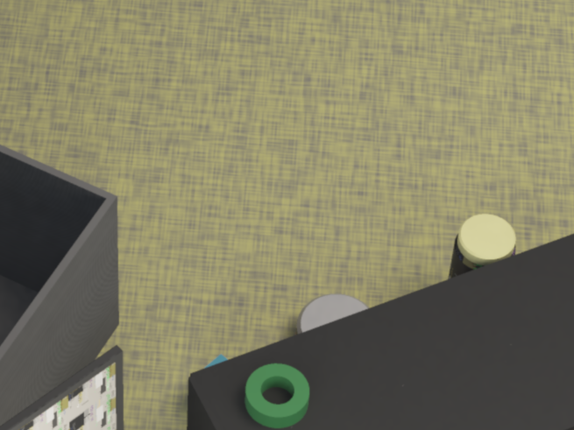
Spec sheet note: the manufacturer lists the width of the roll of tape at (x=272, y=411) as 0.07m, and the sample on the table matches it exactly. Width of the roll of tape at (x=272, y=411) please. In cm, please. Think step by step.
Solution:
Actual span ≈ 7.0 cm (as stated)
So the width is 7.0 cm.
